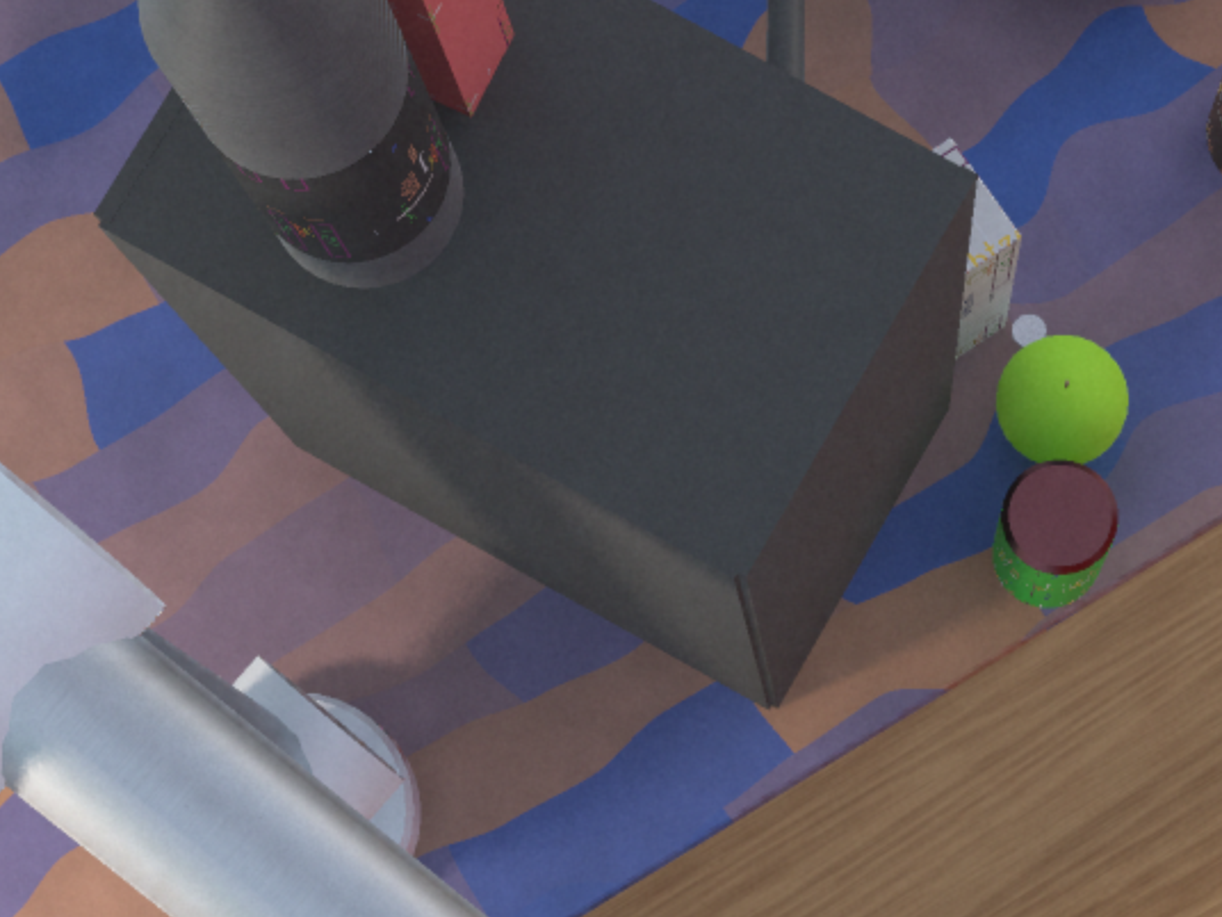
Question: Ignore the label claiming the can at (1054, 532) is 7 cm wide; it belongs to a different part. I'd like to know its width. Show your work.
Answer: Depth: about 158.3 cm
Edges: (998, 520), (1109, 547)
Span in the image = sqrt((1109 - 998)^2 + (547 - 520)^2) = 114 px
Focal length: about 2820 px
Real span = depth * span in the image / focal length = 158.3 * 114 / 2820 = 6.4 cm
